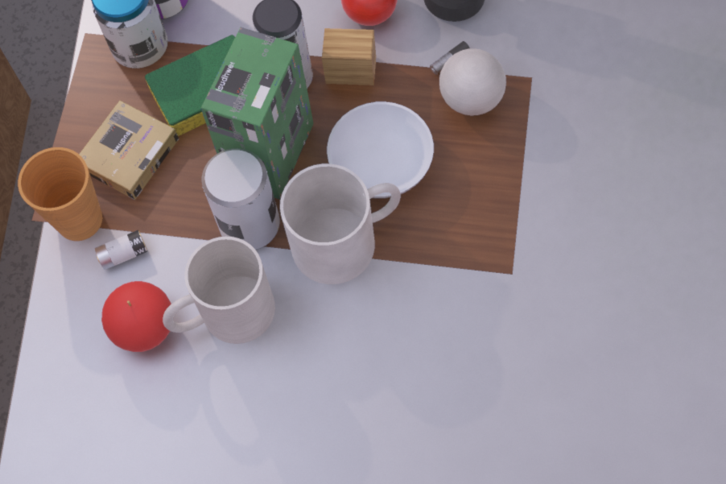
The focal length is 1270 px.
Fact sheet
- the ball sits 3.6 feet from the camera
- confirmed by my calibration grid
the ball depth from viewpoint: 3.6 feet.
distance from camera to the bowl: 3.7 feet.
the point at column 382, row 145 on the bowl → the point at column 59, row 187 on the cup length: 0.9 feet.
